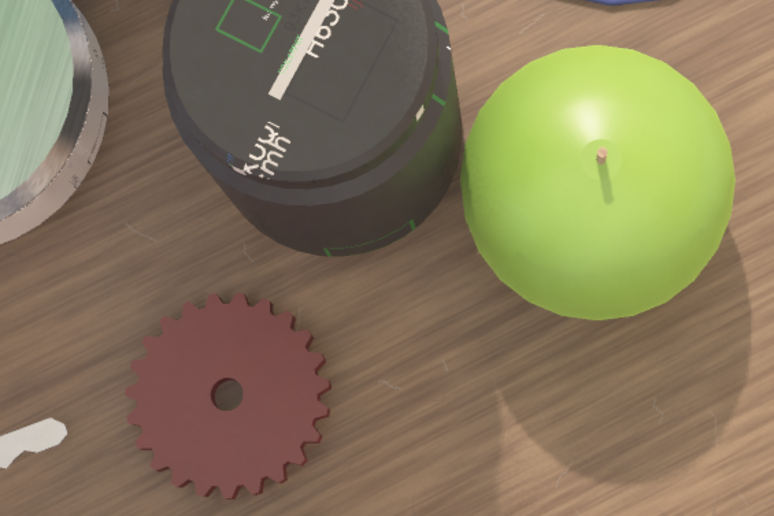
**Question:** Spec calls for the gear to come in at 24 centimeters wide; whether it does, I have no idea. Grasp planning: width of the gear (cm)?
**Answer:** About 5.2 centimetres.

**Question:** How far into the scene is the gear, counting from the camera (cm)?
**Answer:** About 61.4 centimetres.

